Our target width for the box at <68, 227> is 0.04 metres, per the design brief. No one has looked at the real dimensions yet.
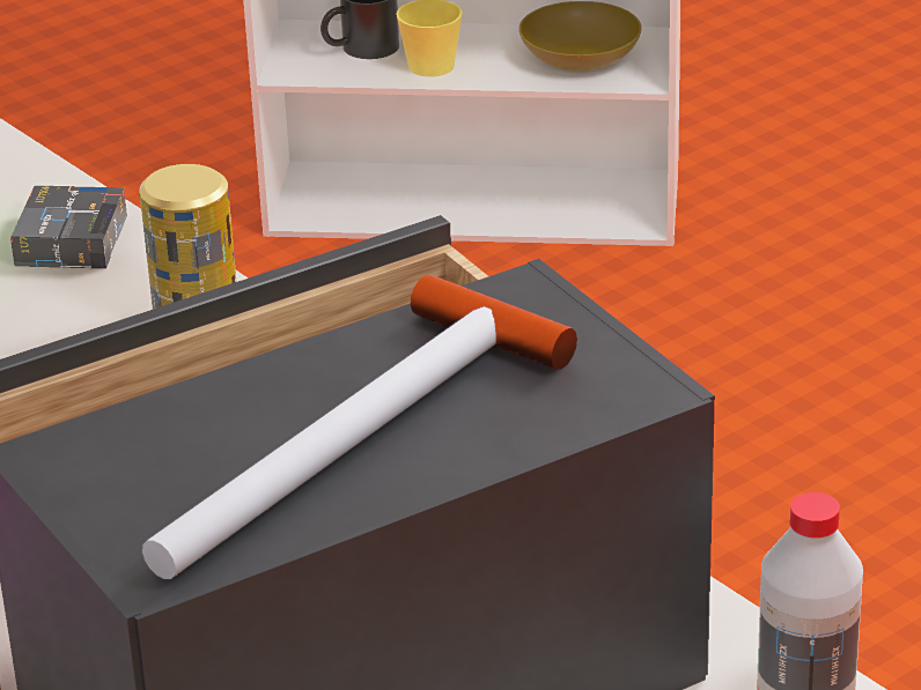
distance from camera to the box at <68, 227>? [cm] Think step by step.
Real span ~ 8.3 cm
Edges: (17, 225), (122, 228)
Apparent span = sqrt((122 - 17)**2 + (228 - 225)**2) = 105 px
Focal length ~ 2850 px
Distance from the camera = focal length * real span / apparent span = 2850 * 8.3 / 105 = 225.3 cm
